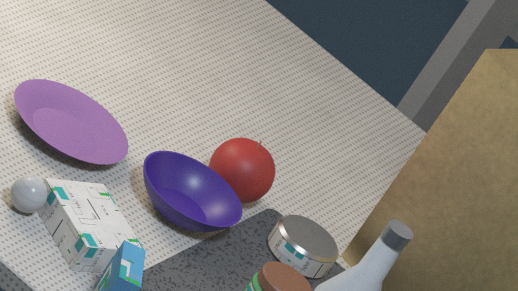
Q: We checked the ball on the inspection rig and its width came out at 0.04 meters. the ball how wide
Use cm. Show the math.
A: Physical size ≈ 4.0 cm (as stated)
Answer: 4.0 cm
